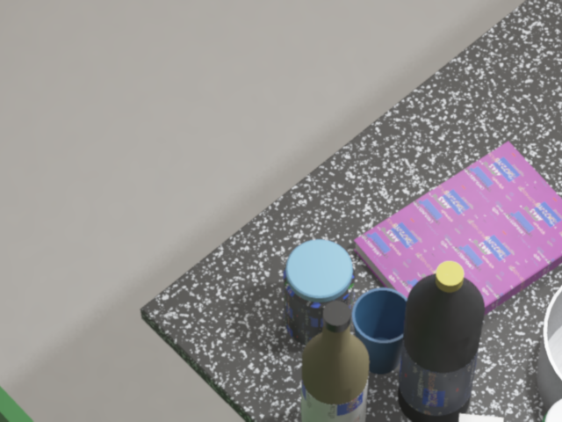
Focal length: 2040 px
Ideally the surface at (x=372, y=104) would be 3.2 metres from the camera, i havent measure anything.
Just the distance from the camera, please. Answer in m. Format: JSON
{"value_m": 3.66}
